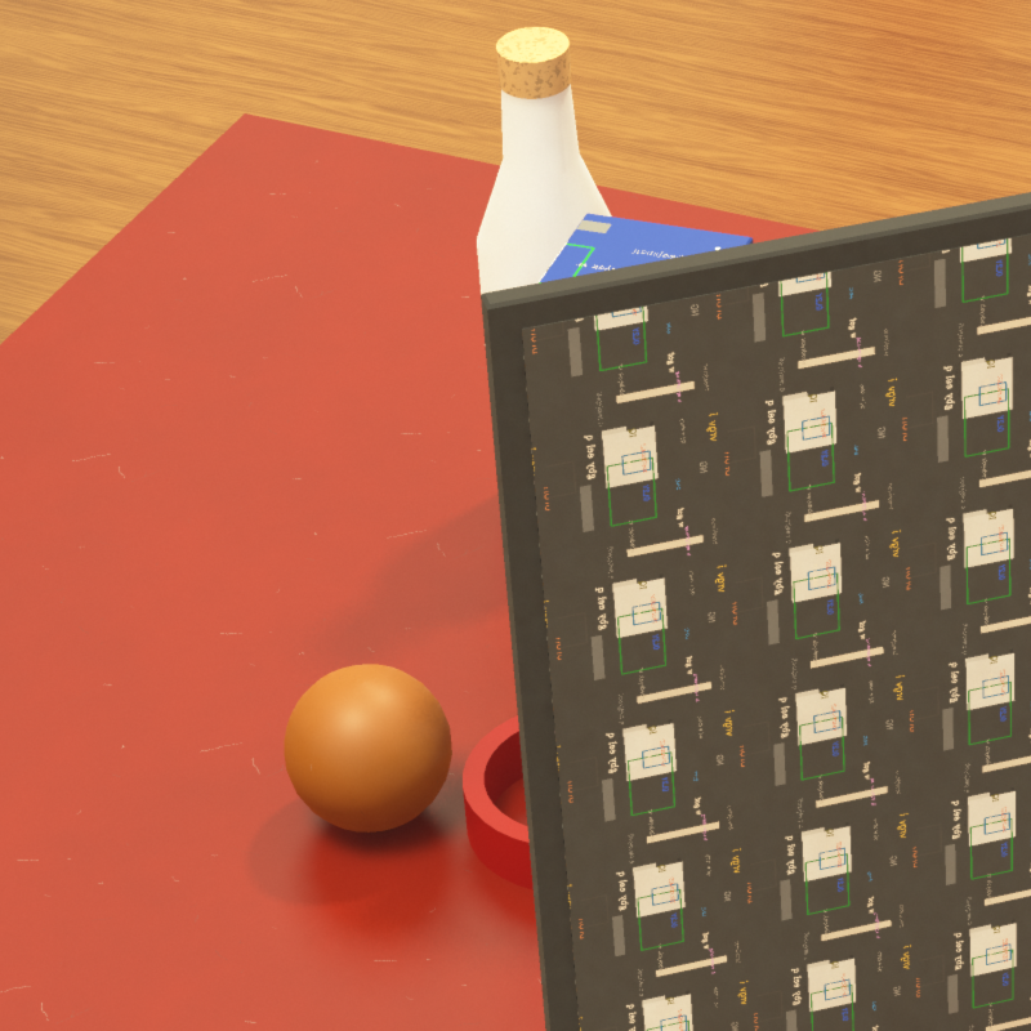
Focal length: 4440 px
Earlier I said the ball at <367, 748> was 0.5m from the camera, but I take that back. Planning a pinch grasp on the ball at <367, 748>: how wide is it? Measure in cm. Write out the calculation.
Distance from the camera ≈ 174.9 cm
Edge pixels: (305, 804), (430, 691)
Apparent size = √((430 - 305)² + (804 - 691)²) = 169 px
Real size = distance from the camera × apparent size / focal length = 174.9 × 169 / 4440 = 6.7 cm
